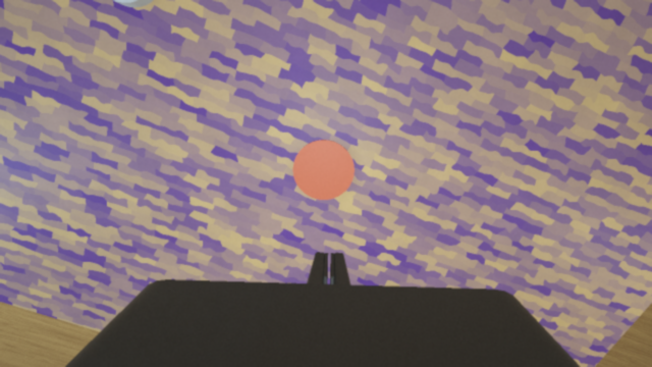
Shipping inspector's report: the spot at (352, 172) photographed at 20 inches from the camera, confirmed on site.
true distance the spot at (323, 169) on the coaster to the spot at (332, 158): 1.1 inches
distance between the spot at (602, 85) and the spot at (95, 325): 44.5 inches
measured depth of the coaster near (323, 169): 20 inches
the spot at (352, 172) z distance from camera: 20 inches
